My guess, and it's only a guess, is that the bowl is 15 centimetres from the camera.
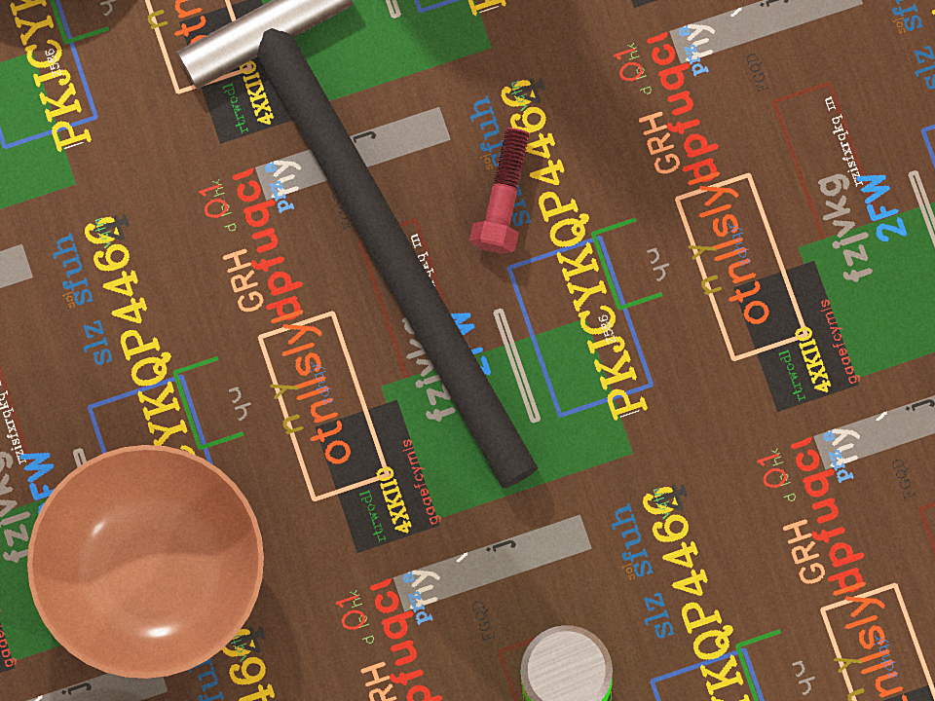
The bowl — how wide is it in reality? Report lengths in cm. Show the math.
Depth ≈ 285.9 cm
Edges: (40, 614), (250, 509)
Span in pixels = √((250 - 40)² + (614 - 509)²) = 235 px
Focal length ≈ 4770 px
Actual span = depth · span in pixels / focal length = 285.9 · 235 / 4770 = 14.1 cm
